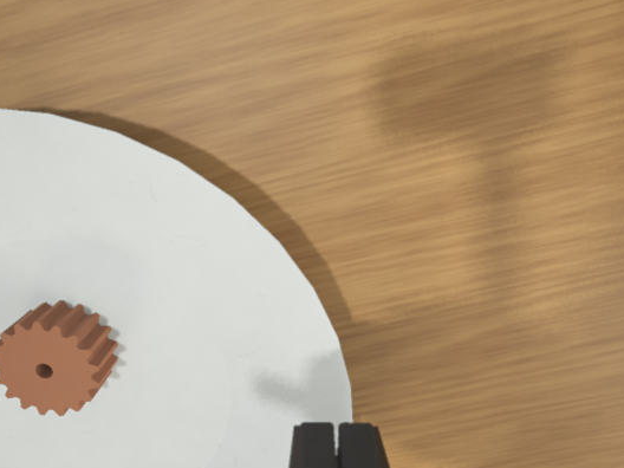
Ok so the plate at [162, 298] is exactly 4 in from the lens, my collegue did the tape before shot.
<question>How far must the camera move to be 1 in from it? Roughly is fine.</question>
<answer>It works out to 3 in.</answer>
